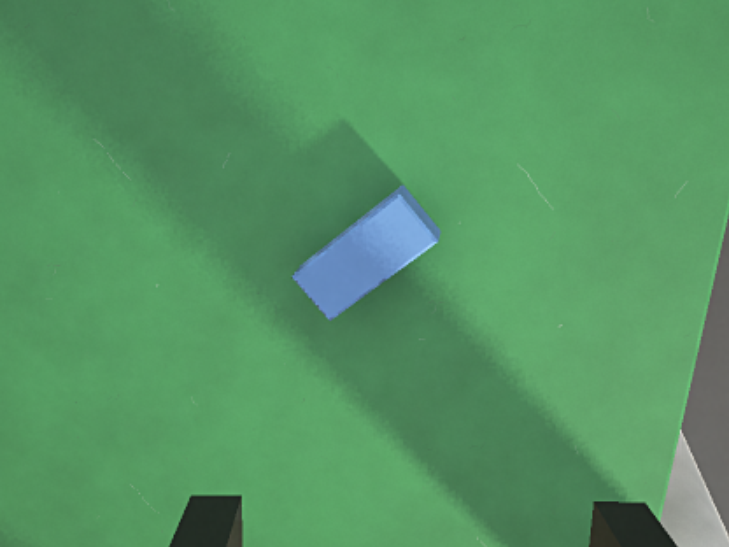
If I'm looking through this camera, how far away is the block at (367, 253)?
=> 323mm
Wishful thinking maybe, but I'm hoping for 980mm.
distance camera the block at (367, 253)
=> 323mm
